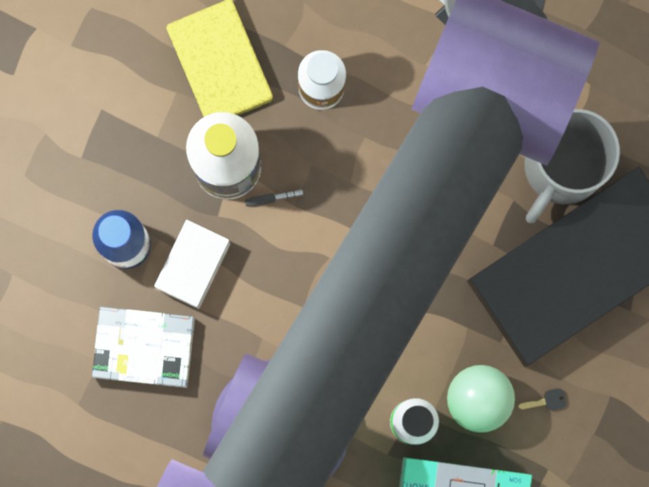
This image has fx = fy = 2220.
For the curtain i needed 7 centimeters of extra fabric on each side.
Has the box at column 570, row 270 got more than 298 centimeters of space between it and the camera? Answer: No.
